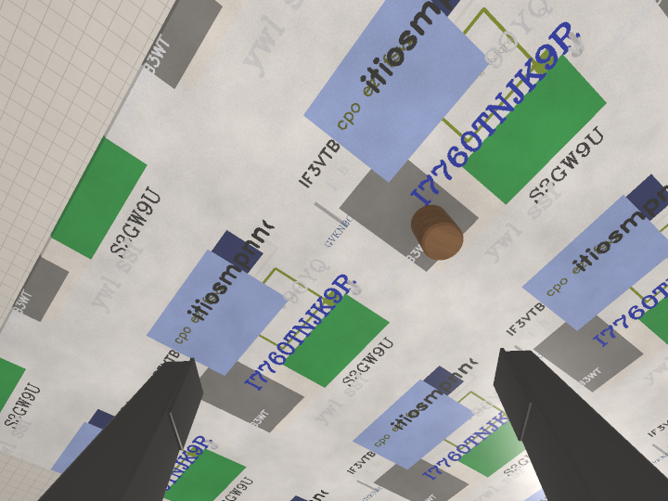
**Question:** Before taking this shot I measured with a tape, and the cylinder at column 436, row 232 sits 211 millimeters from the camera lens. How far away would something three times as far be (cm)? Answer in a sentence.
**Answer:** That would be 63.3 centimetres.

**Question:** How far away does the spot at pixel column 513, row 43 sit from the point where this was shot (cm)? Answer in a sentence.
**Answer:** The camera is 20 centimetres from the spot at pixel column 513, row 43.

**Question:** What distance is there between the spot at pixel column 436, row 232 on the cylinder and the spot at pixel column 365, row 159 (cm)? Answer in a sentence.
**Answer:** I get 5.5 centimetres.

